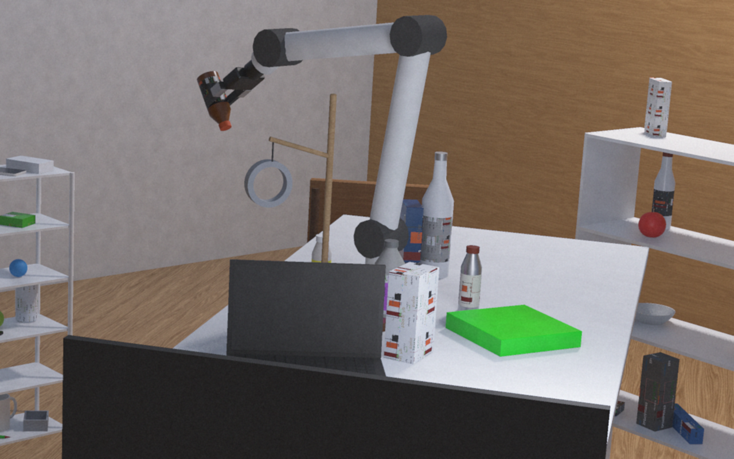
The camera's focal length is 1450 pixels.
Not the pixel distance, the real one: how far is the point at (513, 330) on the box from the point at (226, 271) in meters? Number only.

3.96

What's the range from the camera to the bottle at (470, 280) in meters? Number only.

3.2

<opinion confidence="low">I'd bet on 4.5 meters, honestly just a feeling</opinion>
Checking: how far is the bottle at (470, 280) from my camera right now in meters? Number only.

3.2

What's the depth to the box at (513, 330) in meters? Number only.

2.98

